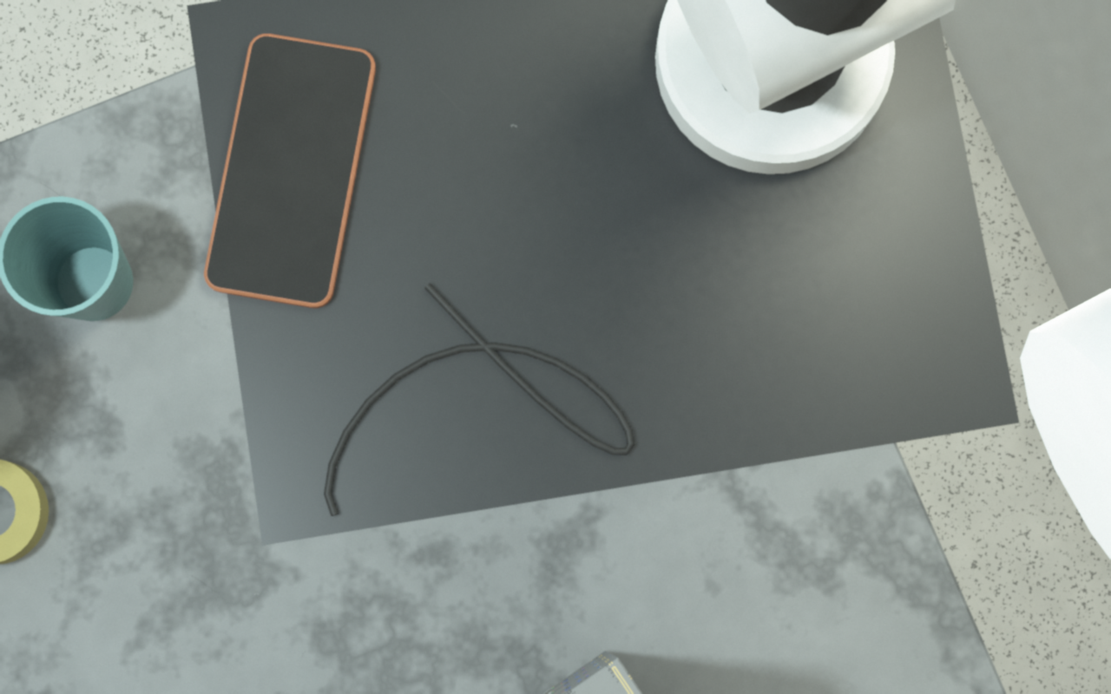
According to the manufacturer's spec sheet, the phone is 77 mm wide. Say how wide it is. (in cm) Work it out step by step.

Actual size ≈ 7.7 cm (from the question)
There's nothing to calculate: the width is 7.7 cm.
